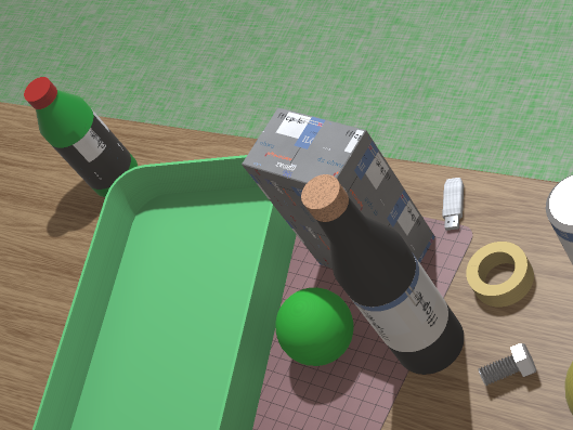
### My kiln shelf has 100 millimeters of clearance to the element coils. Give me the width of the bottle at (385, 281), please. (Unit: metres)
about 0.058 meters

